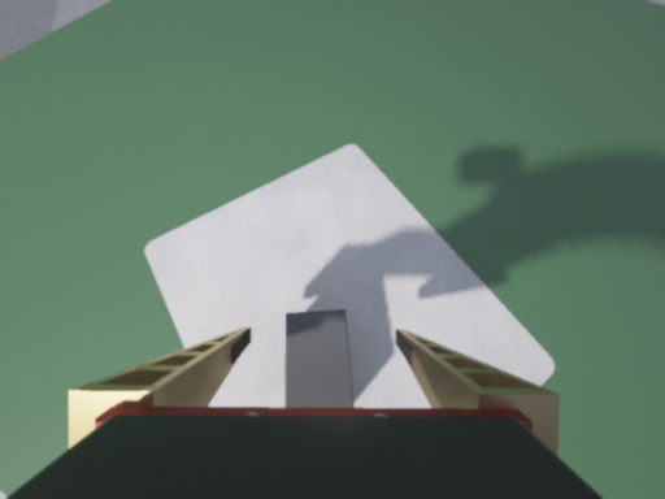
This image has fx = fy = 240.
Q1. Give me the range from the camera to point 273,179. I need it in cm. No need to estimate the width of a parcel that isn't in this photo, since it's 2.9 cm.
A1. 25.7

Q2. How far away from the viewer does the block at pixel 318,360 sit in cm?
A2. 14.2

